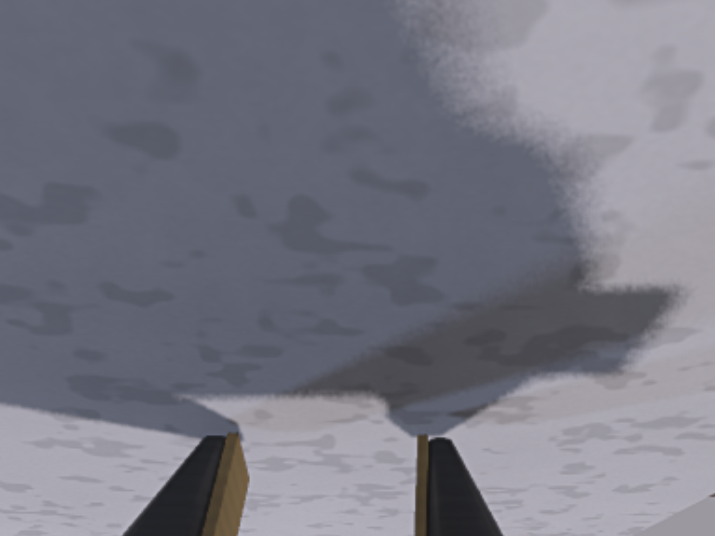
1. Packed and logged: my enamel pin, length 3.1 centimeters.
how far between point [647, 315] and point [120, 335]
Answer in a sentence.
It comes to 5 centimeters.
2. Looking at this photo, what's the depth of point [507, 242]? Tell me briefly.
Close to 6.1 centimeters.
